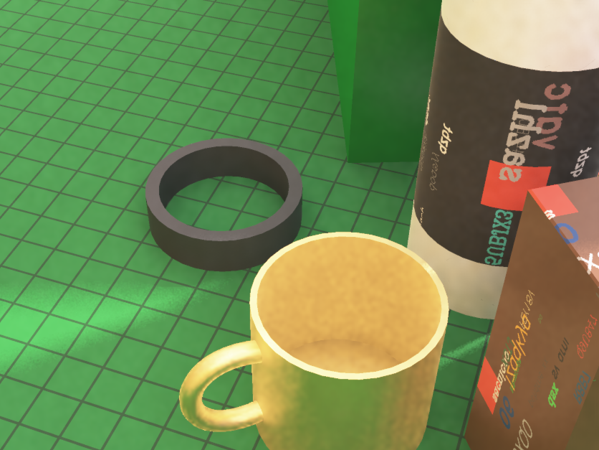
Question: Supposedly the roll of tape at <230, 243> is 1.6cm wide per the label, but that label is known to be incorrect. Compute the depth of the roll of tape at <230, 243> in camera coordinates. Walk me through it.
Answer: Physical span ~ 8.8 cm
Endpoints: (147, 204), (302, 204)
Span in pixels = 302 - 147 = 155 px
Focal length ~ 900 px
Distance from the camera = focal length * physical span / span in pixels = 900 * 8.8 / 155 = 51.1 cm
